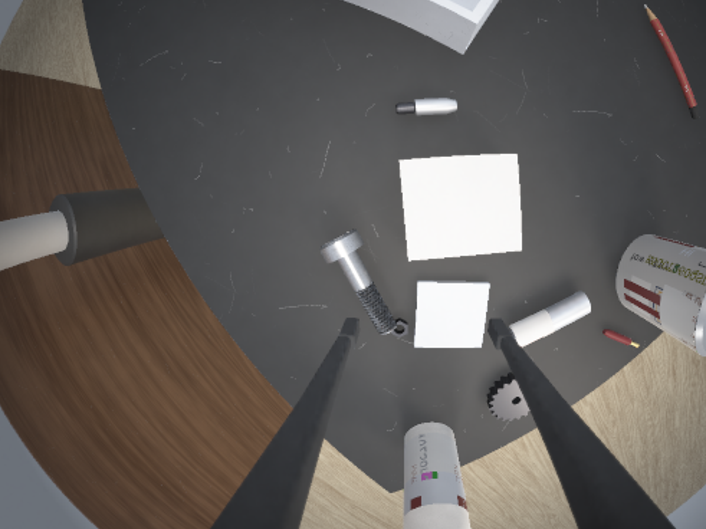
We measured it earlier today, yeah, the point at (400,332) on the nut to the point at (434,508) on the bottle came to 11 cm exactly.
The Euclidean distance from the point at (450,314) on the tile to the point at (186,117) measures 22 cm.
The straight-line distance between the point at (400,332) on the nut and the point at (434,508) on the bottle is 11 cm.
